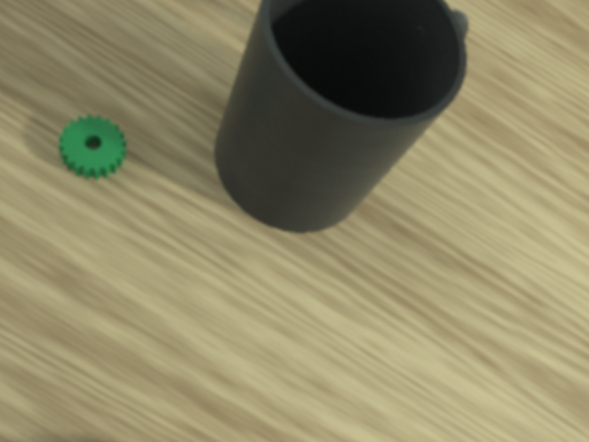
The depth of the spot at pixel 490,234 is 34.7 cm.
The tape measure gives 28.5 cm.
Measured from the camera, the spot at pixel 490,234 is 28.5 cm away.
